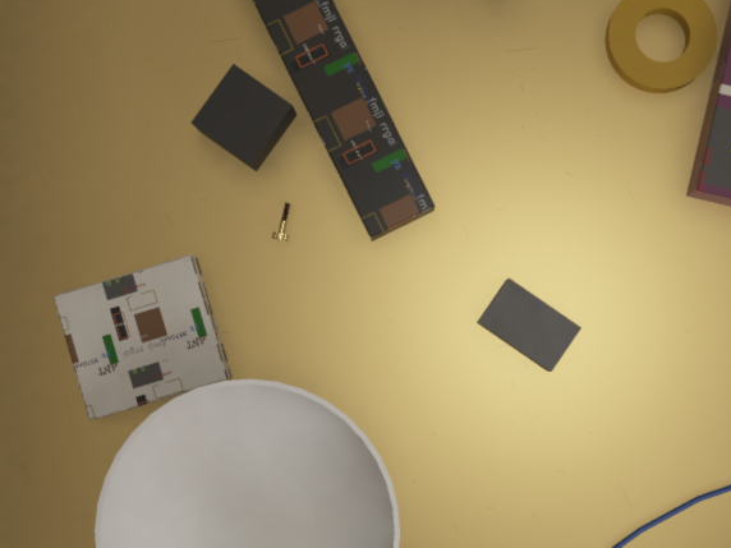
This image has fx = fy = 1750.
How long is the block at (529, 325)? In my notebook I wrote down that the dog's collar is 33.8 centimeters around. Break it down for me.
Depth ~ 100.0 cm
Endpoints: (492, 299), (565, 350)
Apparent size = sqrt((565 - 492)**2 + (350 - 299)**2) = 89 px
True size = depth * apparent size / focal length = 100.0 * 89 / 1750 = 5.1 cm
